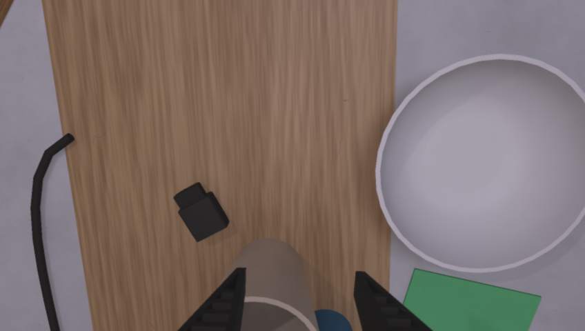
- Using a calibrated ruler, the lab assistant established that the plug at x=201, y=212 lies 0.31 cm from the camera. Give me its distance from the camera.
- 0.31 cm can't be right. It looks like about 0.31 meters.
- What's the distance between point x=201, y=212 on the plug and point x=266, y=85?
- 0.102 meters.
